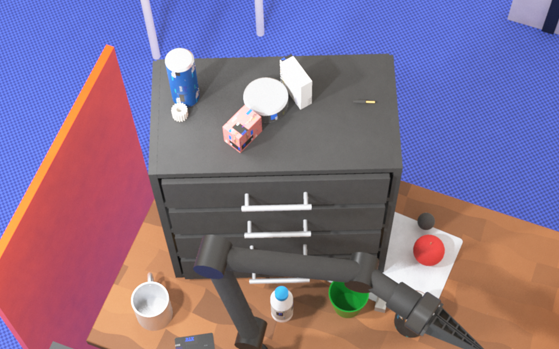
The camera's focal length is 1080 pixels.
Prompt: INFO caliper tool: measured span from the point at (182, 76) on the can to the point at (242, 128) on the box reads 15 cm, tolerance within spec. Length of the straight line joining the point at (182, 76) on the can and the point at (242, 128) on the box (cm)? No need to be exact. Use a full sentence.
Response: The point at (182, 76) on the can and the point at (242, 128) on the box are 15 cm apart.

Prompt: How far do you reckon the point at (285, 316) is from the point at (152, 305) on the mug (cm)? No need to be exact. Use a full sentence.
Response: Measured point to point, the point at (152, 305) on the mug and the point at (285, 316) are 31 cm apart.

